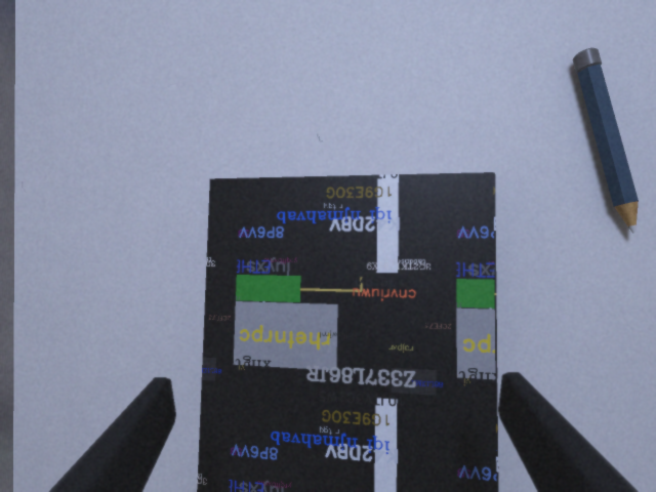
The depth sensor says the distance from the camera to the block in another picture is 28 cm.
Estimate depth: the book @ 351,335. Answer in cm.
18.8 cm
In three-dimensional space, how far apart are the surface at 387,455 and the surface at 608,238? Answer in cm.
13.9 cm
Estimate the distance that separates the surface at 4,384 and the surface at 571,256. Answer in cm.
129 cm
